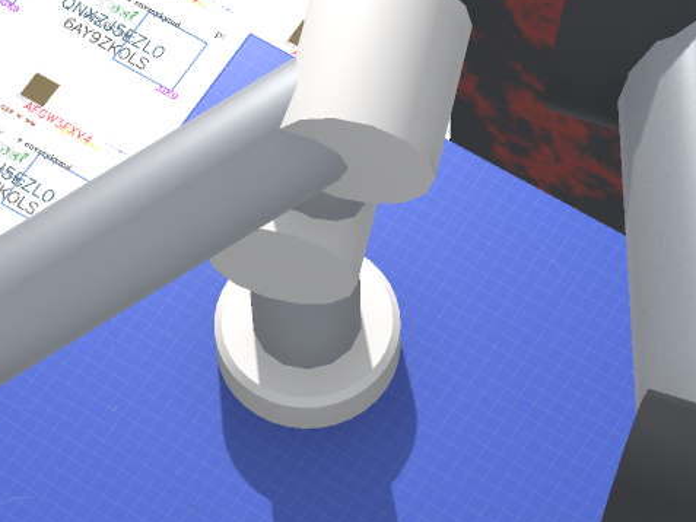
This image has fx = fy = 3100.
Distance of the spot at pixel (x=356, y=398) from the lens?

Around 1.64 m.

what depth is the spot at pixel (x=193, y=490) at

Around 1.64 m.

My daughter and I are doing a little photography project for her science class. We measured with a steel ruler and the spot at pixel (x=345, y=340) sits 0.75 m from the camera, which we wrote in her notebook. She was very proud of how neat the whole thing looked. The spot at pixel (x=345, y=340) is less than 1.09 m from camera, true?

Yes.

